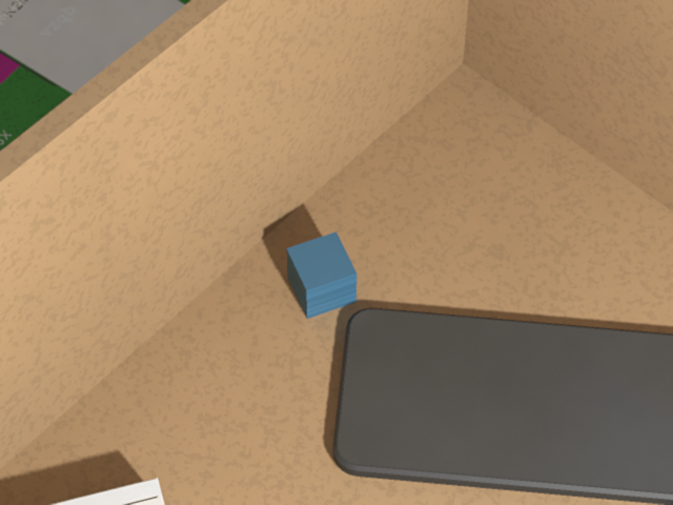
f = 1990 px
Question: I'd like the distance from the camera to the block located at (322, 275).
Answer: 0.82 m

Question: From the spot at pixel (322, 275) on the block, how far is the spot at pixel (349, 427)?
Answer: 0.07 m

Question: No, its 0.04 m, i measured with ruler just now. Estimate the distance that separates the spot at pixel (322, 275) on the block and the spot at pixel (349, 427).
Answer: 0.04 m

